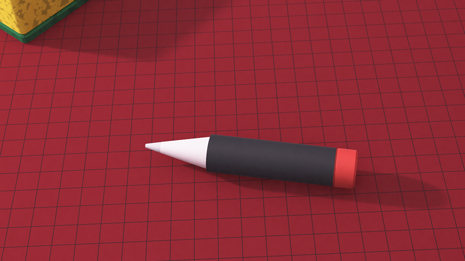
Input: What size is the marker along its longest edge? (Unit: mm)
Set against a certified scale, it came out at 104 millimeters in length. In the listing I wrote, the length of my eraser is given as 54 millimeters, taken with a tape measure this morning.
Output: 104 millimeters
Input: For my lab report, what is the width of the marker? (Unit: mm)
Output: approx. 18 millimeters
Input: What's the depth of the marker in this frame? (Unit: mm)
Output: approx. 378 millimeters
